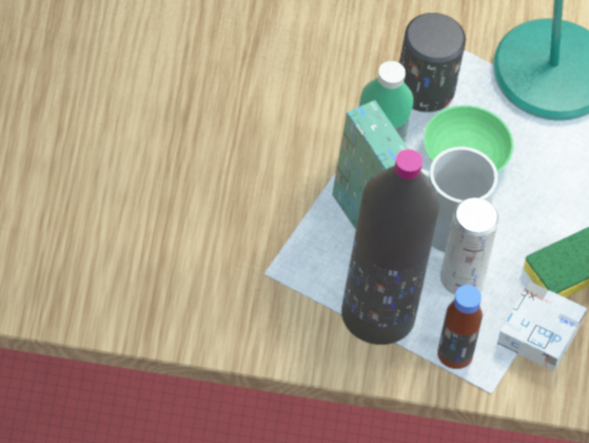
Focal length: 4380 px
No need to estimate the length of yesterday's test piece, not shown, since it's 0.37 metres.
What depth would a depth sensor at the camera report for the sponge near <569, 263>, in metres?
The camera is 5.14 metres from the sponge near <569, 263>.
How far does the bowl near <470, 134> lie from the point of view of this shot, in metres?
It's roughly 5.26 metres from the lens.
